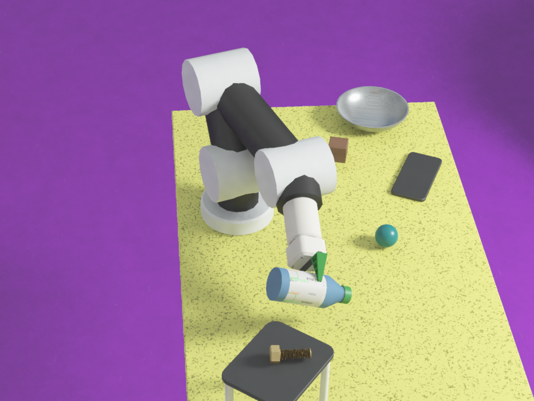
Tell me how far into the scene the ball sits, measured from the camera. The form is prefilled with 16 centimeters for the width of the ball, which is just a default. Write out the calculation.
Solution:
Real span ~ 4.0 cm
Endpoints: (378, 228), (394, 243)
Apparent span = sqrt((394 - 378)**2 + (243 - 228)**2) = 22 px
Focal length ~ 1260 px
Distance = focal length * real span / apparent span = 1260 * 4.0 / 22 = 229.1 cm
